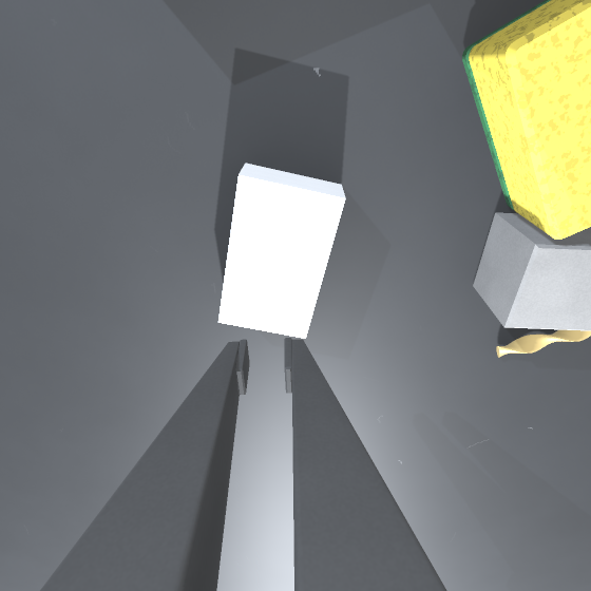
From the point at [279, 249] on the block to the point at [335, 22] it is 8.7 cm.
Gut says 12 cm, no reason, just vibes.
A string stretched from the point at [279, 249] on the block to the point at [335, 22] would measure 8.7 cm.
